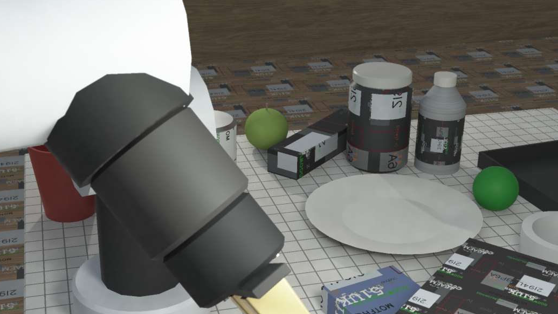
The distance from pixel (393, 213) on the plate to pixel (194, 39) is 138.5 inches.
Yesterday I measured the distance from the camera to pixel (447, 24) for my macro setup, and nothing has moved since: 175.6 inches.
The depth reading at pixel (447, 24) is 175.6 inches.
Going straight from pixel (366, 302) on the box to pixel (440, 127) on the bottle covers 14.1 inches.
